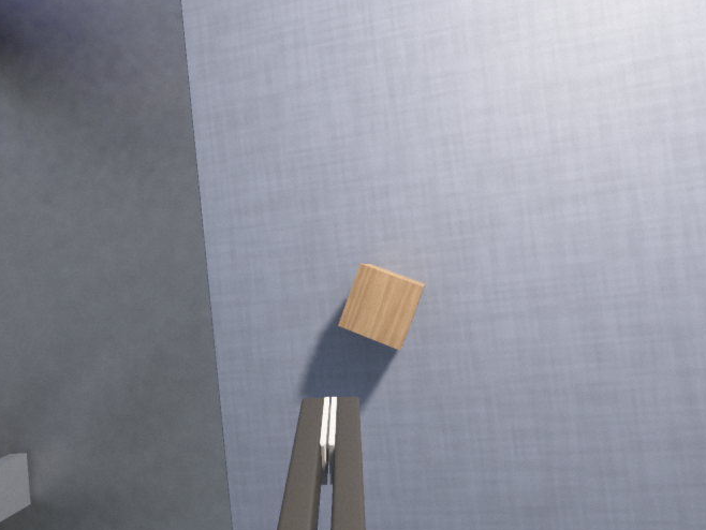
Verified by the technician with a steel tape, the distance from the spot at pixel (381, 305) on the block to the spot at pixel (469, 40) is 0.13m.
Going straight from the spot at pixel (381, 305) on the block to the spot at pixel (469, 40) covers 0.13m.
